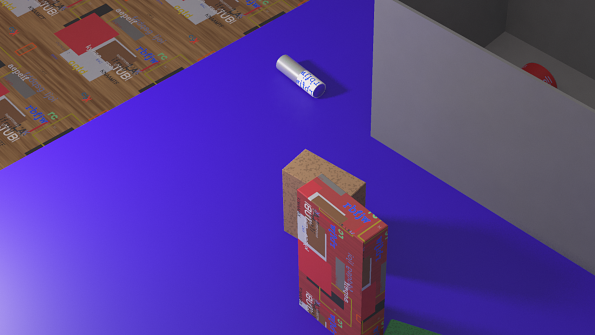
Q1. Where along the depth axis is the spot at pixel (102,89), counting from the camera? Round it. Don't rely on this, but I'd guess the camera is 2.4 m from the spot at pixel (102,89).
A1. ~2.9 m

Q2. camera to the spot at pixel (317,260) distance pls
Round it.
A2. ~1.5 m

